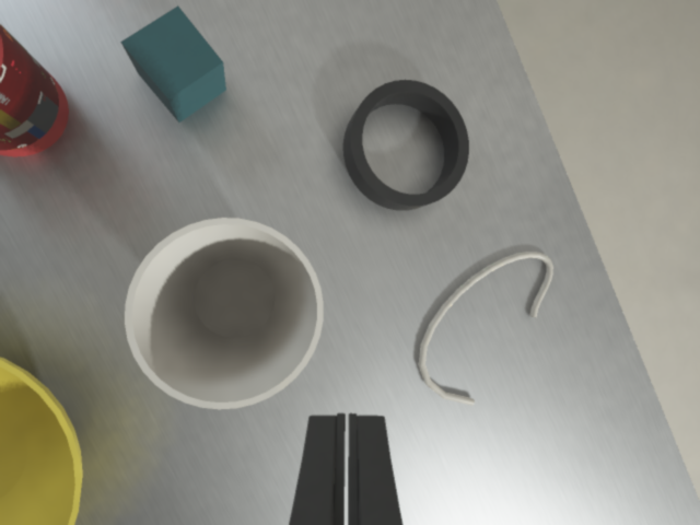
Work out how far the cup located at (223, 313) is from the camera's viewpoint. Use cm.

29.2

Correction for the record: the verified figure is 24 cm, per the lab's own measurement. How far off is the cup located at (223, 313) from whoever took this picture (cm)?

24

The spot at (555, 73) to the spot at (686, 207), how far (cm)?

54.7

